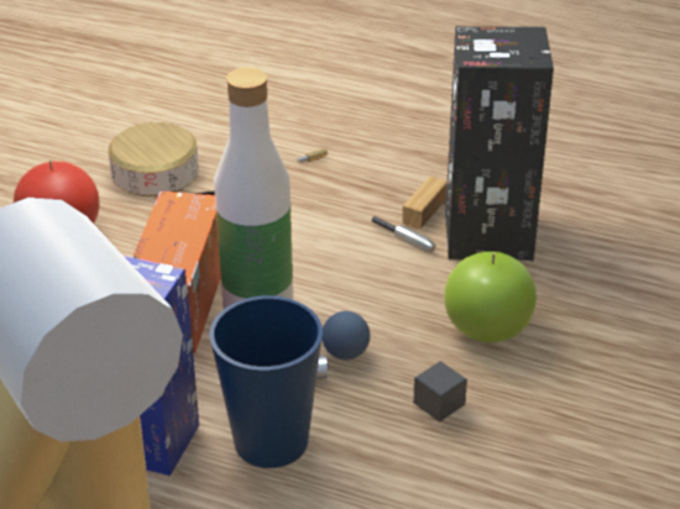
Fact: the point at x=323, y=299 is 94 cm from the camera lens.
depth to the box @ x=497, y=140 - 91.2 cm
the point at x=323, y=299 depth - 94 cm
